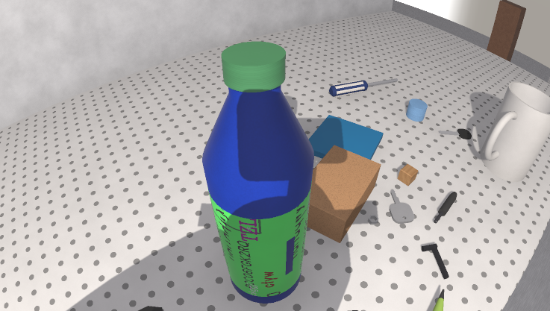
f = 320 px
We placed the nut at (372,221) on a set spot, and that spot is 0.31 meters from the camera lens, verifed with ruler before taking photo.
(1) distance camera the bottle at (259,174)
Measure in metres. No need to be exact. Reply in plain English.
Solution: In camera coordinates, the bottle at (259,174) has a depth of 0.16 meters.
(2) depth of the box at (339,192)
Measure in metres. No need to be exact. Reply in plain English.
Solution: The z-distance from the camera to the box at (339,192) is 0.3 meters.
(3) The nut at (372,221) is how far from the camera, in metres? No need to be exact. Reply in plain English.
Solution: The depth of the nut at (372,221) is 0.31 meters.
